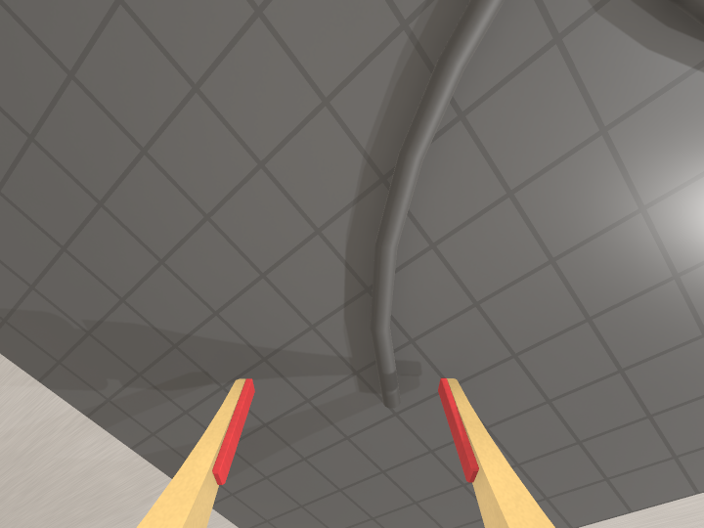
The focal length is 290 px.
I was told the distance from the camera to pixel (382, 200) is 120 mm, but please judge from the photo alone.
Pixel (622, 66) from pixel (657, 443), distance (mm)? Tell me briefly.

About 132 mm, straight-line.

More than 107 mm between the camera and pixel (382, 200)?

no

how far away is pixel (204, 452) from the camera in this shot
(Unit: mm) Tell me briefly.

Depth: 76 mm.

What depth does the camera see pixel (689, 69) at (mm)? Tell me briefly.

I'd estimate 68 mm.

